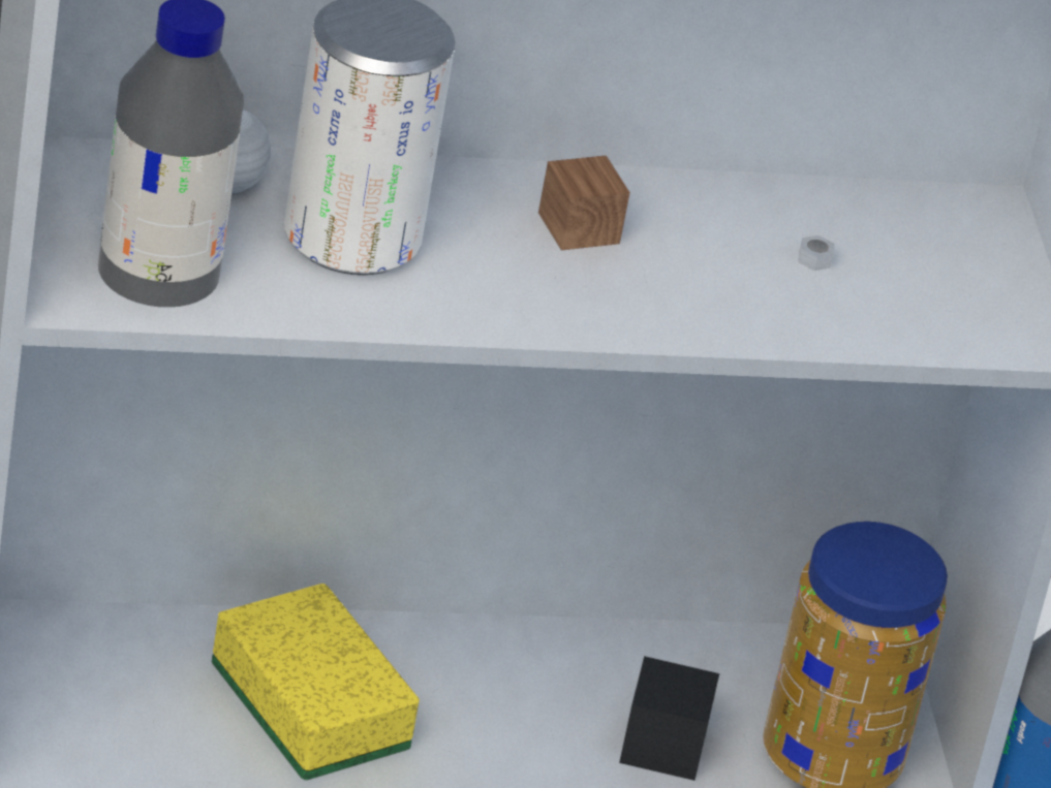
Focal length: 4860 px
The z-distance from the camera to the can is 2.24 m.
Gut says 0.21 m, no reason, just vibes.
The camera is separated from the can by 2.24 m.
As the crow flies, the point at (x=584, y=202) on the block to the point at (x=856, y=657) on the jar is 0.29 m.
